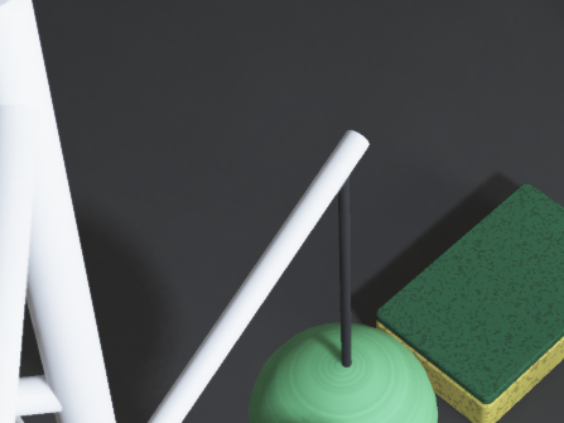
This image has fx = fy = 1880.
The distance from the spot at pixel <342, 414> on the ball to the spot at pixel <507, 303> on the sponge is 11.4 inches.
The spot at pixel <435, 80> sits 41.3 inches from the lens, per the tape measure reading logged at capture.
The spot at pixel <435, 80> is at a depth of 41.3 inches.
